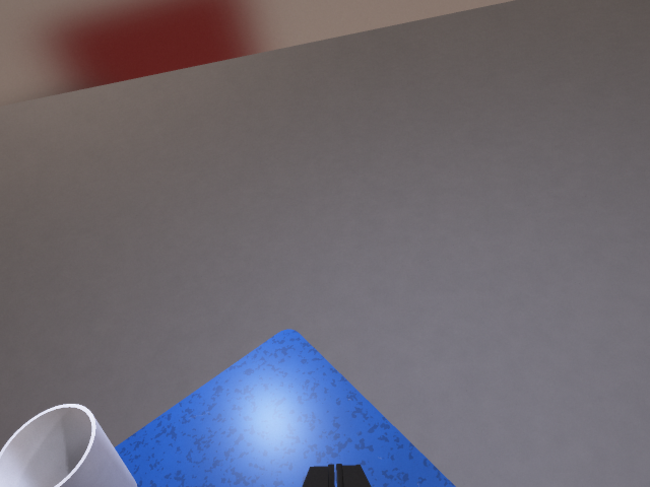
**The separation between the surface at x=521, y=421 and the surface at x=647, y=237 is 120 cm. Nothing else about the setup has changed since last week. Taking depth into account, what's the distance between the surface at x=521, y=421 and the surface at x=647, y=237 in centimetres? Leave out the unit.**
120

